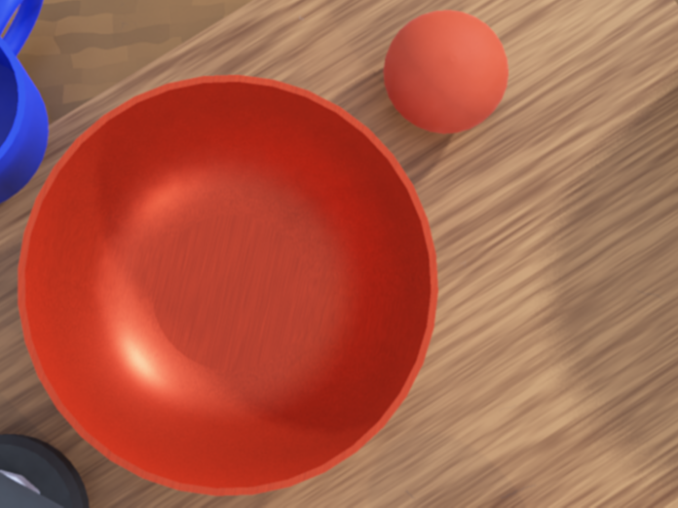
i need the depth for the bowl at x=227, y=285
around 0.73 meters
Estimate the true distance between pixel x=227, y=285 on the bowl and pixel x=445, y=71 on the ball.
around 0.142 meters
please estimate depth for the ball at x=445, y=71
around 0.694 meters
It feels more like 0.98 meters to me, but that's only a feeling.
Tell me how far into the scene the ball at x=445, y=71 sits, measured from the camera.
around 0.694 meters
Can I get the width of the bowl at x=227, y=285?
around 0.177 meters
